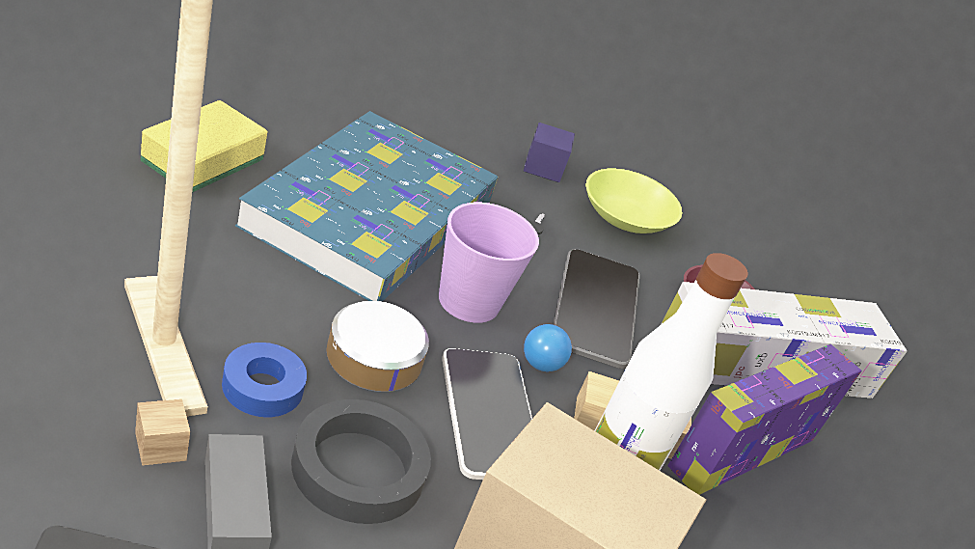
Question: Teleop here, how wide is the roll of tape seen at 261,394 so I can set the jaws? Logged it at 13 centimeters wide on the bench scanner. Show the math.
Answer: True span ≈ 13.0 cm, as given
So the width is 13.0 cm.
